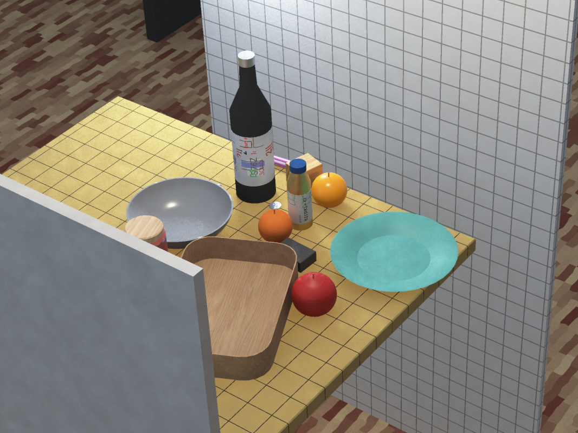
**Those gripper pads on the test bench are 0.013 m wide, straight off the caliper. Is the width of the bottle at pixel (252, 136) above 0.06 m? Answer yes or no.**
yes

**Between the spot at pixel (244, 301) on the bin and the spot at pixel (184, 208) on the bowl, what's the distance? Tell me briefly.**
~0.29 m

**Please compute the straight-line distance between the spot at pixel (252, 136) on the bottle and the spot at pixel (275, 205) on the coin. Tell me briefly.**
0.15 m

